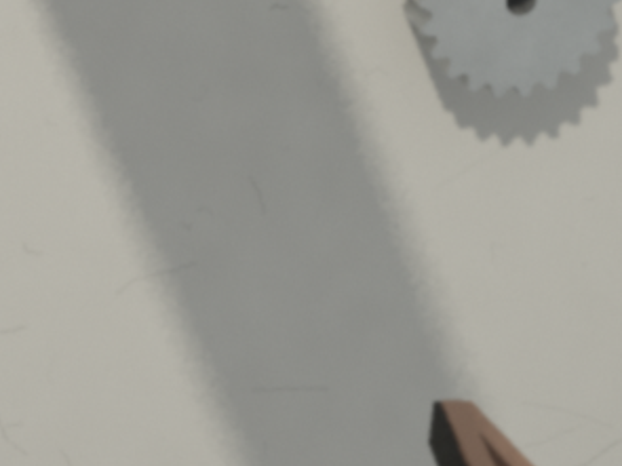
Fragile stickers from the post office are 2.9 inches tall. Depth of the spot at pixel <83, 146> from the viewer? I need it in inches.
About 12.3 inches.

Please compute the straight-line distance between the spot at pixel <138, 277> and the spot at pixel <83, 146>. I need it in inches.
It comes to 1.7 inches.

